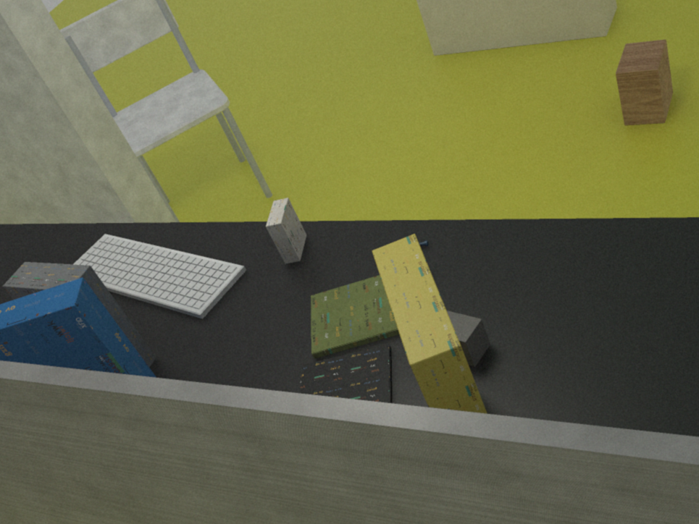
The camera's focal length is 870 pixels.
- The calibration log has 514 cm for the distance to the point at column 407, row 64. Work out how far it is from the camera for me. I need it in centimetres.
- 514 cm
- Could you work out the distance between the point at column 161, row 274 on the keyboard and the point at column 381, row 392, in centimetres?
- 78.3 cm
